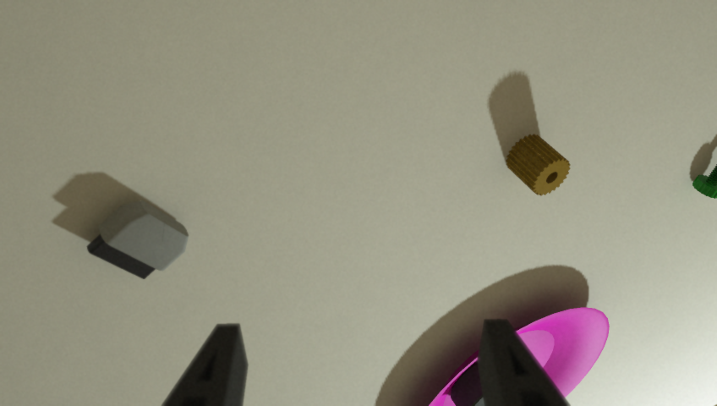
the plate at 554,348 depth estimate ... 51.2 cm.
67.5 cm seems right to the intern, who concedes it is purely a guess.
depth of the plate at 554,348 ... 51.2 cm.
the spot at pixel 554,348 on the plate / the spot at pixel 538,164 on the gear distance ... 24.9 cm.
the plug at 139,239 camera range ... 23.9 cm.
